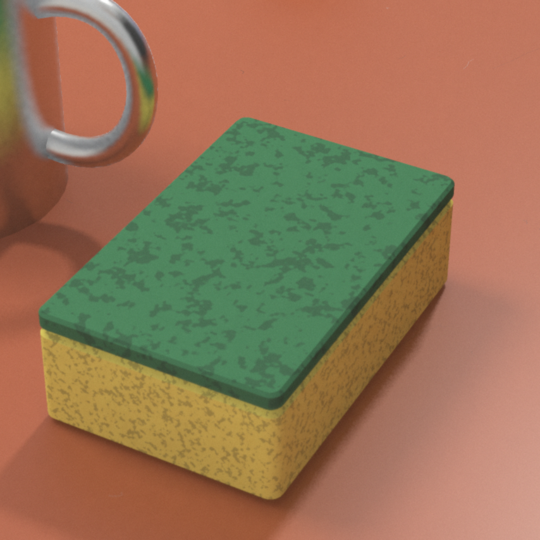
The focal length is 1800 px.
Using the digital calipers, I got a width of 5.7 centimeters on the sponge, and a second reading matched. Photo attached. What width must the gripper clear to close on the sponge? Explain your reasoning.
True size: about 5.7 cm (from the question)
So the width is 5.7 cm.
